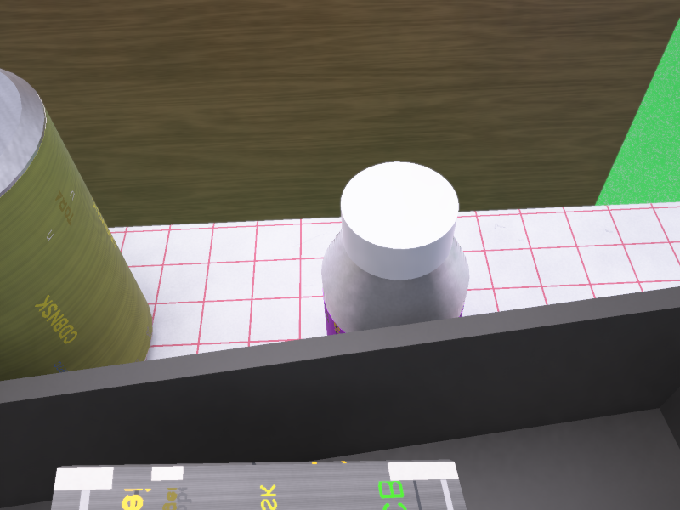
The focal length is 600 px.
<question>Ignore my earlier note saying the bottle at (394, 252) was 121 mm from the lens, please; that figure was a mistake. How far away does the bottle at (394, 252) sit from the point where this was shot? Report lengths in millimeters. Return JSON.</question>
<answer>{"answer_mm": 145}</answer>
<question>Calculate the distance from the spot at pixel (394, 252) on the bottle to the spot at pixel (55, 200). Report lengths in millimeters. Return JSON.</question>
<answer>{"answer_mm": 92}</answer>
